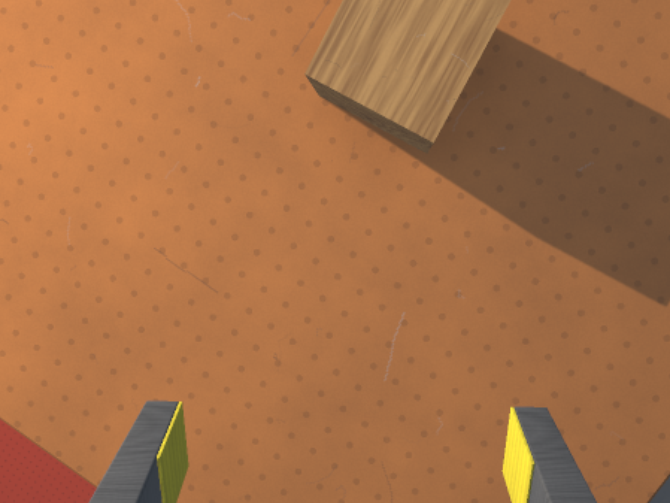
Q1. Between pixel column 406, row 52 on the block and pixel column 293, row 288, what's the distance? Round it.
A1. ~4 inches

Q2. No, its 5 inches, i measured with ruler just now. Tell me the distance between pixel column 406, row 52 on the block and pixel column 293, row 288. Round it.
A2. 5 inches

